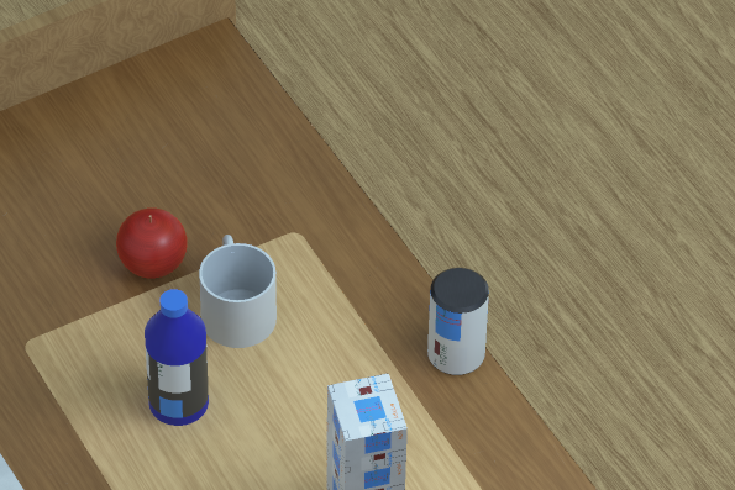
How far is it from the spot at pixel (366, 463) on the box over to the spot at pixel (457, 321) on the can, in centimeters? Approx. 27 centimeters
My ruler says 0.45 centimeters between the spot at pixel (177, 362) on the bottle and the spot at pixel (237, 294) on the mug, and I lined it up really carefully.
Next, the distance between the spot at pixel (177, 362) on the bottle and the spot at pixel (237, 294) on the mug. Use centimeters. I think there's been a mix-up: it looks like 23 centimeters, not 0.45 centimeters.
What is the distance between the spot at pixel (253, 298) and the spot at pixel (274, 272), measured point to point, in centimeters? Approx. 4 centimeters
